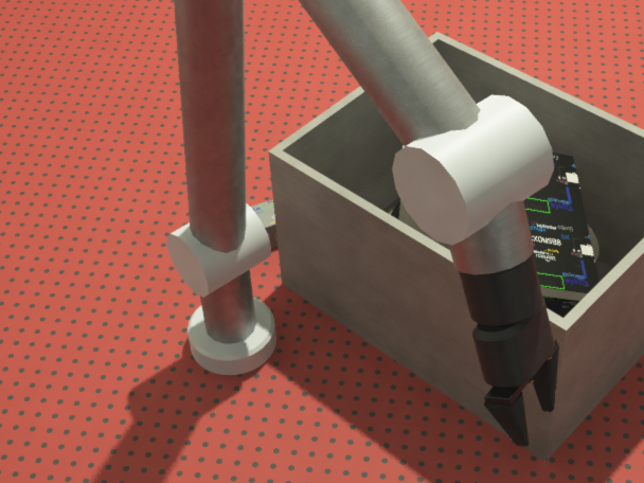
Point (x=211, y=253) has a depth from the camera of 1.21 metres.
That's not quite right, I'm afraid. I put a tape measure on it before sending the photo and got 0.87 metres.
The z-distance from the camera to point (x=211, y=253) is 0.87 metres.
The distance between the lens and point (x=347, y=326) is 0.99 metres.
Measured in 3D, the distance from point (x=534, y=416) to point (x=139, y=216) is 0.44 metres.
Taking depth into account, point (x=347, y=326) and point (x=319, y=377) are 0.06 metres apart.
